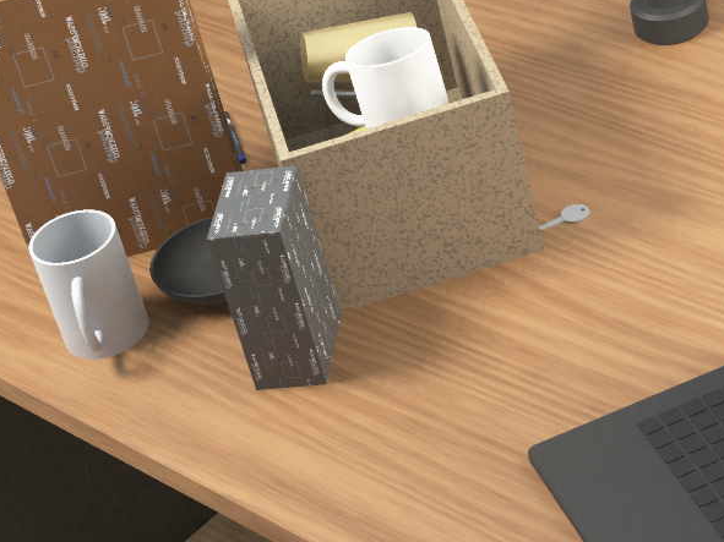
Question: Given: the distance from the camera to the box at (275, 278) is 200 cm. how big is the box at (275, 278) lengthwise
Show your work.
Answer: Depth ≈ 200.0 cm (your figure)
Edges: (243, 172), (305, 385)
Apparent span = √((305 - 243)² + (385 - 172)²) = 222 px
Focal length ≈ 2330 px
True span = depth · apparent span / focal length = 200.0 · 222 / 2330 = 19.1 cm
